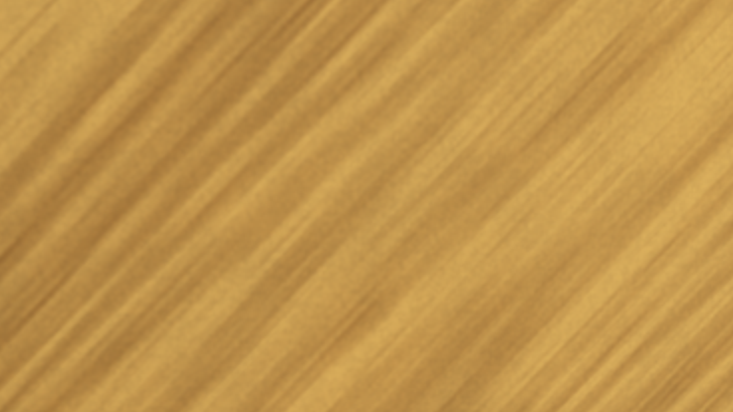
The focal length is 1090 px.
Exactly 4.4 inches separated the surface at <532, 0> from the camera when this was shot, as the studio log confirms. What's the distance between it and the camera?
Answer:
4.4 inches
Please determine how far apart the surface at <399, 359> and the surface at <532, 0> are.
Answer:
1.6 inches
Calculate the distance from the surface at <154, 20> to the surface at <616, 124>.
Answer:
2 inches
